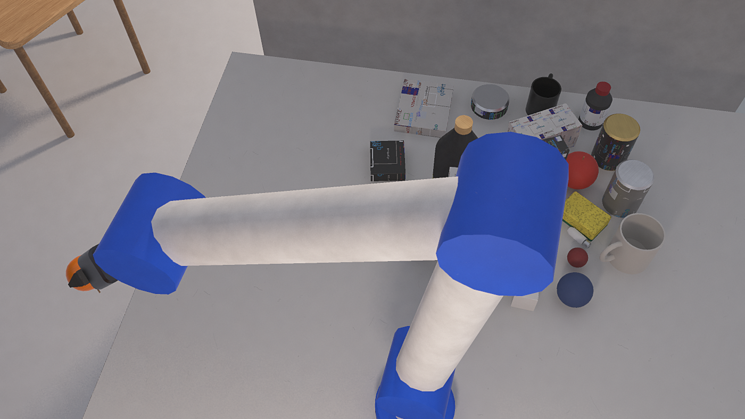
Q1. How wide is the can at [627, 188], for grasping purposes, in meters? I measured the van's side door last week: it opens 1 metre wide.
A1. 0.07 metres

